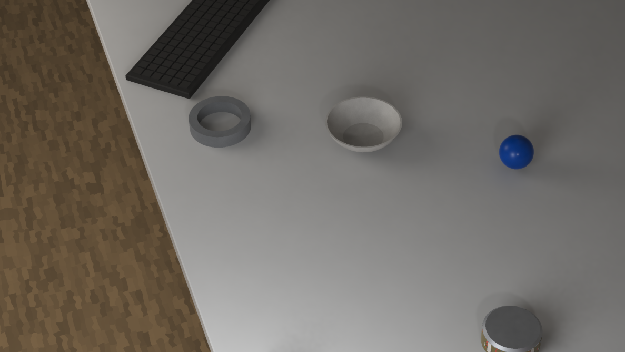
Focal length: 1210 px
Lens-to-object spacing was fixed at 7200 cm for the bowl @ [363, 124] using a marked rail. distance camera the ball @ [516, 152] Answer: 195 cm
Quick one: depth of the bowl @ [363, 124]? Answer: About 207 cm, going by the photo. Is 7200 cm a typo?
